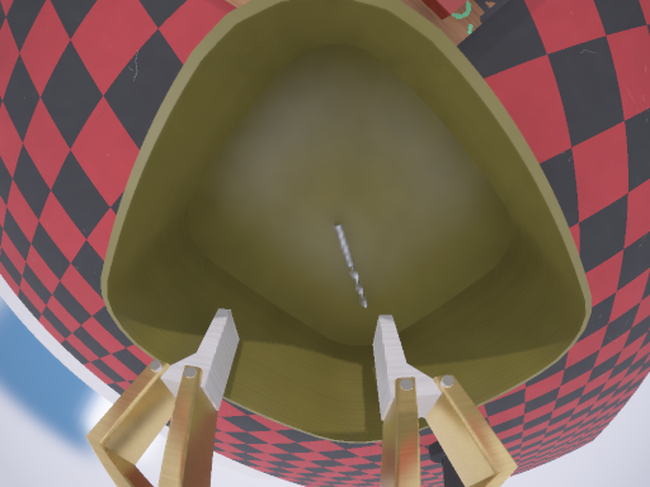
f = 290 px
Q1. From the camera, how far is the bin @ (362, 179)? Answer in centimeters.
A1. Approx. 12.2 cm.

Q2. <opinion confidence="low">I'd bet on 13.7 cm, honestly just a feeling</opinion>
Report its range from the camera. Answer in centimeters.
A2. Approx. 12.2 cm.

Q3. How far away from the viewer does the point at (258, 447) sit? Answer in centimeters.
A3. Approx. 36.7 cm.

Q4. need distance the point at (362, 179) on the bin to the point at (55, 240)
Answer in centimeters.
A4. Approx. 25.5 cm.

